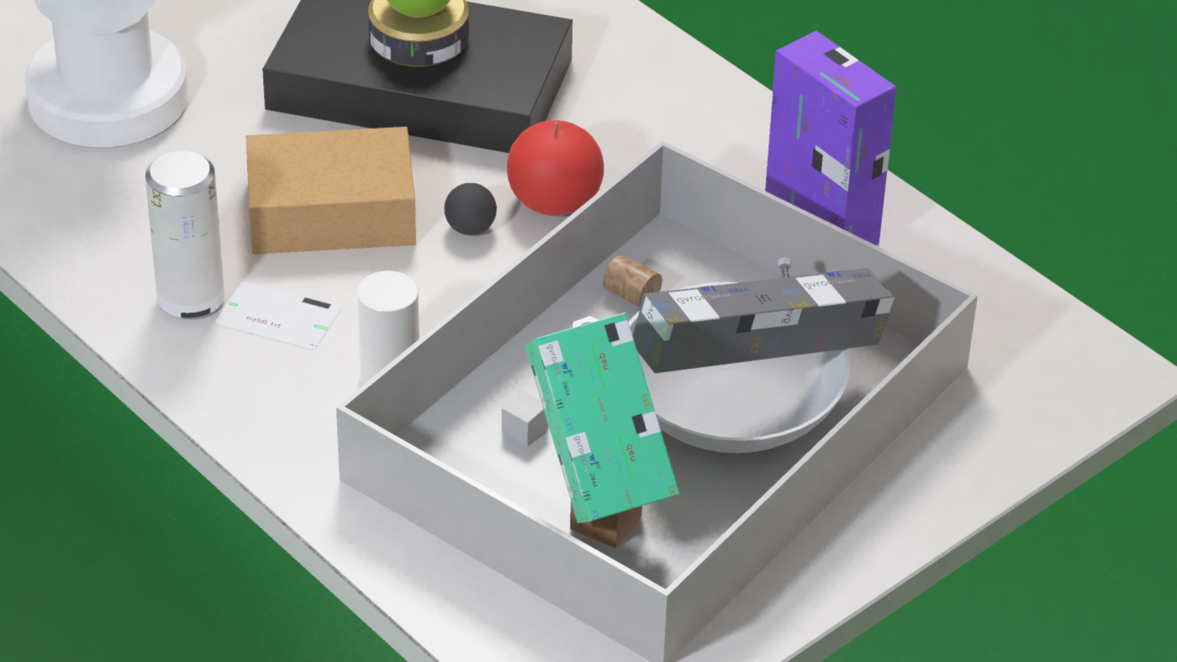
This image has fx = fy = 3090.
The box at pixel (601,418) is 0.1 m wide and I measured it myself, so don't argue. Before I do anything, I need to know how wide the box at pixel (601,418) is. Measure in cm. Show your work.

Physical size ≈ 10.0 cm (given)
No estimate is needed, so the answer is 10.0 cm.
